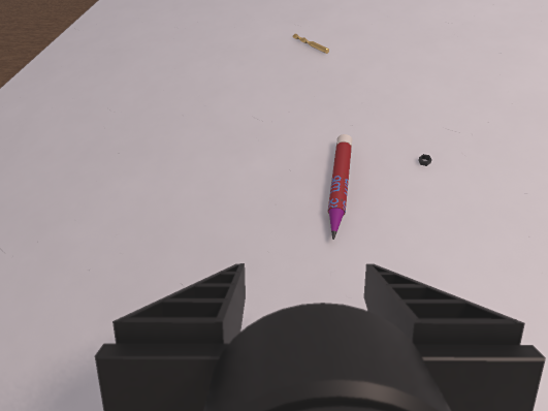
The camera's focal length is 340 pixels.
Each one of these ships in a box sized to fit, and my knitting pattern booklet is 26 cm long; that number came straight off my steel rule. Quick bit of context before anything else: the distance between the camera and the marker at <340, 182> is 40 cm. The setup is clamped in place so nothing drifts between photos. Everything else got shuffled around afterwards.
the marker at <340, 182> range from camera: 40 cm.
